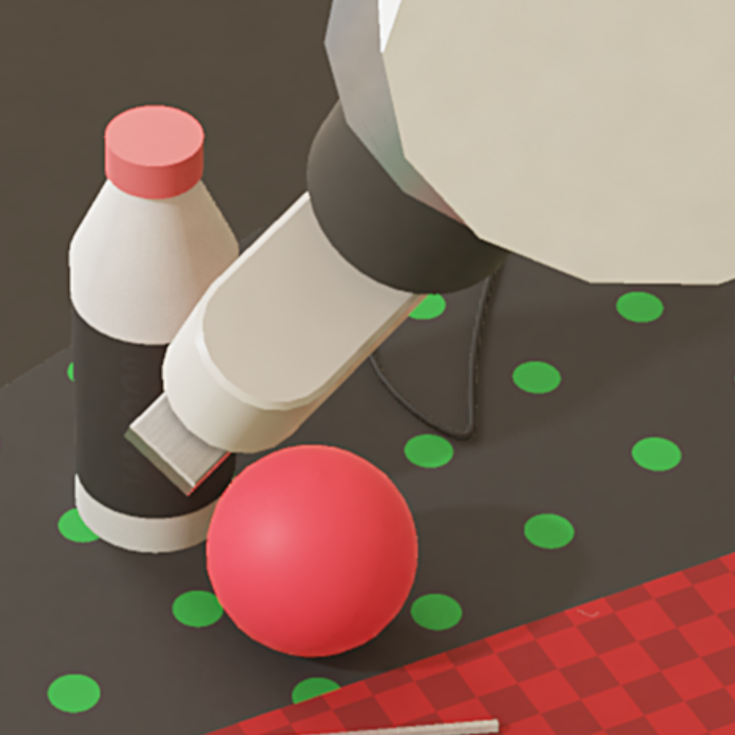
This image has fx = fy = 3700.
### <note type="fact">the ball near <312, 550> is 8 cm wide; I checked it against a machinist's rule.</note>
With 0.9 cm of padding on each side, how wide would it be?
9.8 cm

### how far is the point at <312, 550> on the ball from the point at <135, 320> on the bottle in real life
approximately 11.2 cm

